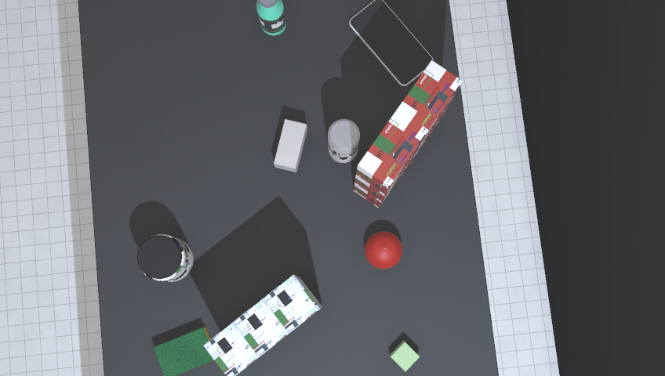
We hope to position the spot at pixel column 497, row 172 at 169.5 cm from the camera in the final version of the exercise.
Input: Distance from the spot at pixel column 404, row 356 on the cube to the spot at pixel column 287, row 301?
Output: The Euclidean distance from the spot at pixel column 404, row 356 on the cube to the spot at pixel column 287, row 301 measures 28.5 cm.
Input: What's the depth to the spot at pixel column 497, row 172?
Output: The camera sees the spot at pixel column 497, row 172 at a depth of 214.9 cm.
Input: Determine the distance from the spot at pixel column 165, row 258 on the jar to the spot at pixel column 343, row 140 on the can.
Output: Going straight from the spot at pixel column 165, row 258 on the jar to the spot at pixel column 343, row 140 on the can covers 35 cm.
